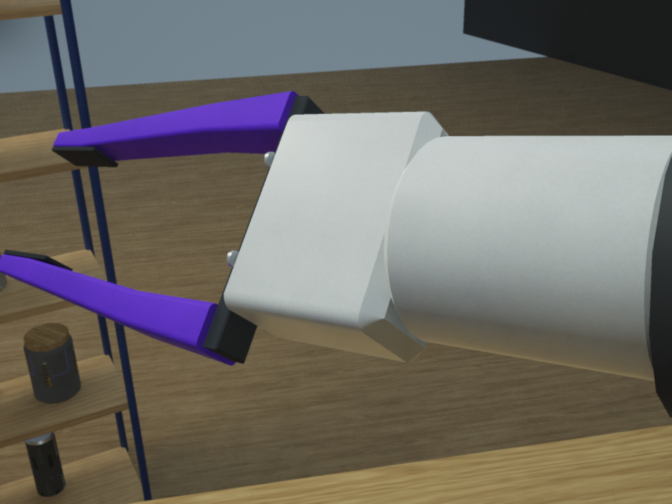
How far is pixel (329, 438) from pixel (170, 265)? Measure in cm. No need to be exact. ~96 cm
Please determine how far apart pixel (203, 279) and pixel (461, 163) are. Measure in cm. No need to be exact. ~220 cm
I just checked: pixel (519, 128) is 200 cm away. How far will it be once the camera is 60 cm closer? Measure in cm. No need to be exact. 140 cm
